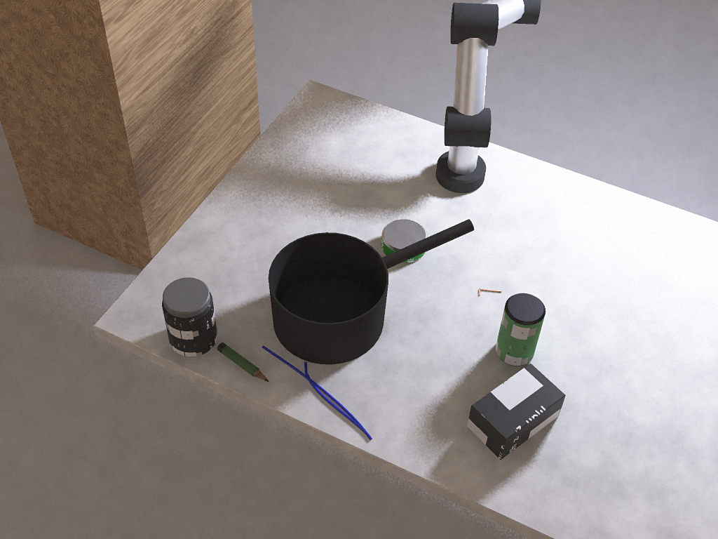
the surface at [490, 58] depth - 3.4 m.
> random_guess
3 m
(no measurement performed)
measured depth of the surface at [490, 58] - 3.4 m.
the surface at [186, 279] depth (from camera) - 1.6 m.
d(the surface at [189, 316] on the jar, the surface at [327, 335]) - 0.2 m.
